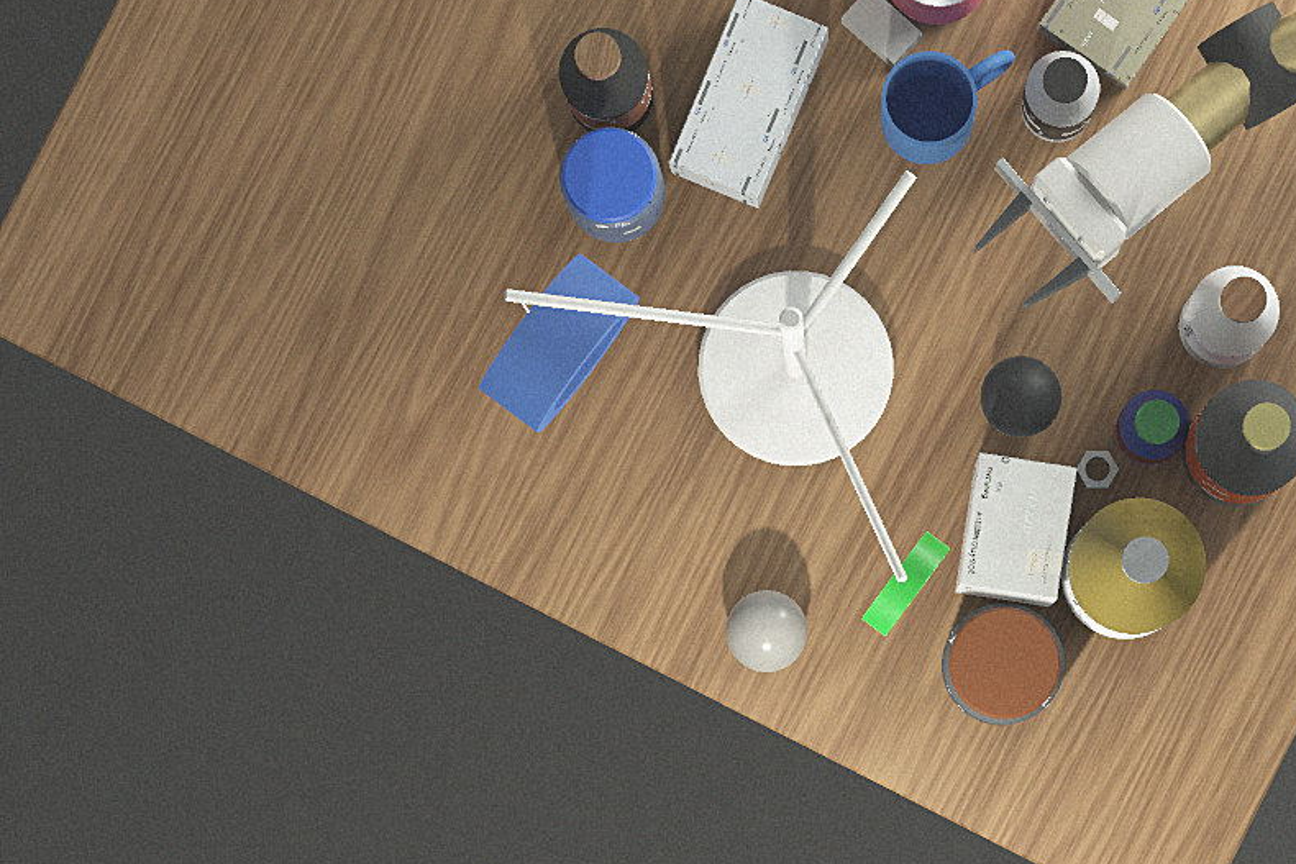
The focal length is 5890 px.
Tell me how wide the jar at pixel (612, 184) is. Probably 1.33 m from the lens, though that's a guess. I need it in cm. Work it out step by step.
Depth ≈ 399.0 cm
Opposite edges: (564, 201), (659, 169)
Span in the image = √((659 − 564)² + (201 − 169)²) = 100 px
Physical span = depth × span in the image ÷ focal length = 399.0 × 100 ÷ 5890 = 6.8 cm
